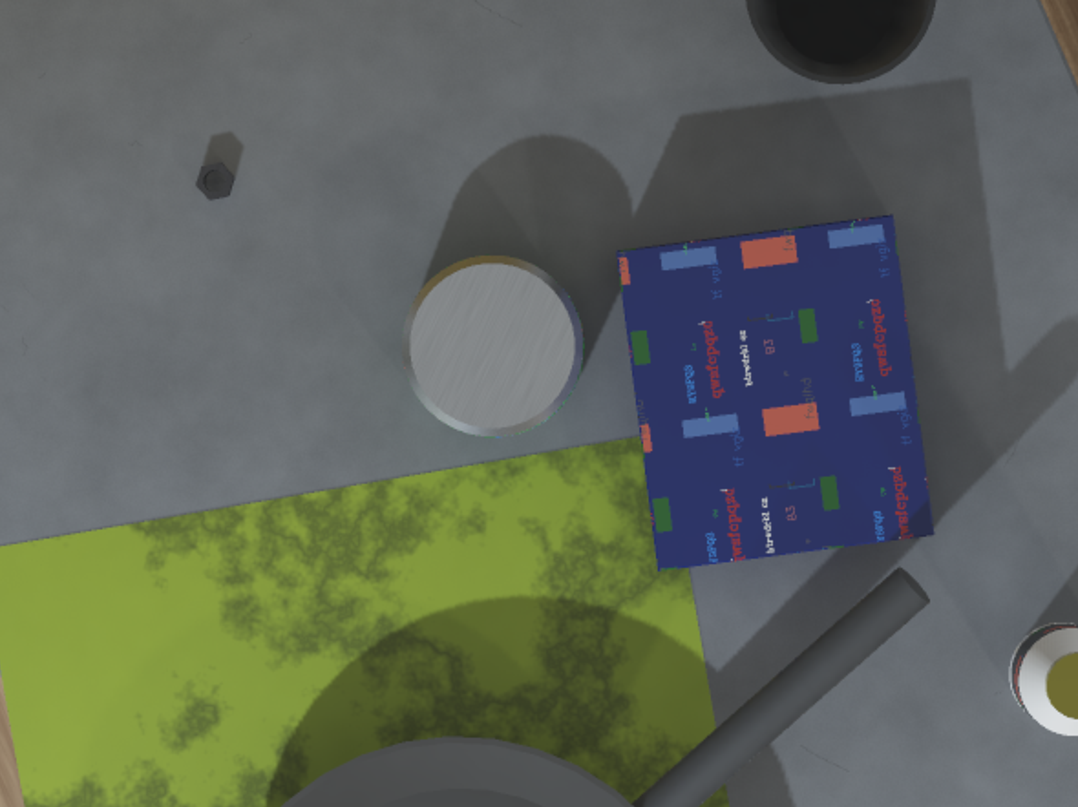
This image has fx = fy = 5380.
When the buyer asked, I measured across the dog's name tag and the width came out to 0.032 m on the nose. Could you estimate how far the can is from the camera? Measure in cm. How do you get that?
Actual size ≈ 8.4 cm
Opposite edges: (402, 345), (583, 345)
Apparent size = 583 − 402 = 181 px
Depth = focal length × actual size / apparent size = 5380 × 8.4 / 181 = 249.7 cm
